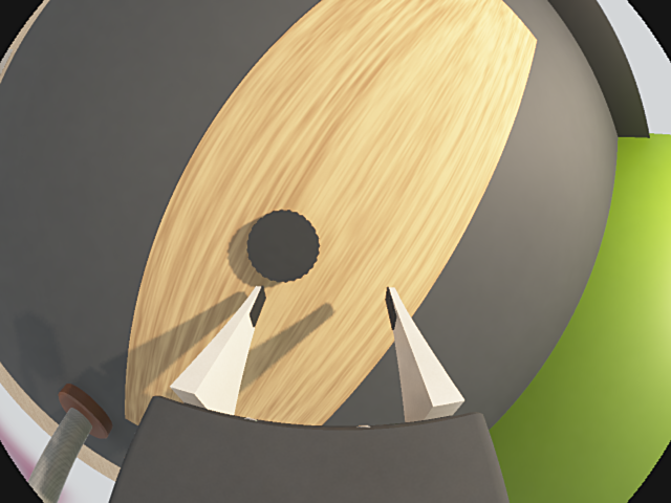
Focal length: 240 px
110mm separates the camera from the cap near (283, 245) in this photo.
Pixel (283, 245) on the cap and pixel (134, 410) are 208mm apart.
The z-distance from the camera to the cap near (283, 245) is 110mm.
